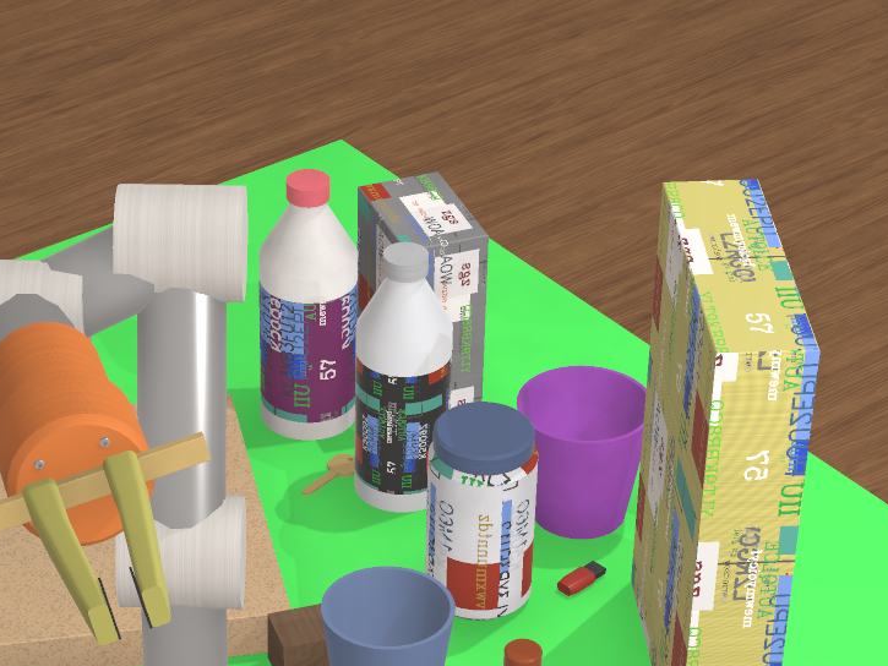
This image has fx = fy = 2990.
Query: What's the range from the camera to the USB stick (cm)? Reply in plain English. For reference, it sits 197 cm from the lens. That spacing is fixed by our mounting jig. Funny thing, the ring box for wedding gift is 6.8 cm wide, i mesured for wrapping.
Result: The depth of the USB stick is 197 cm.
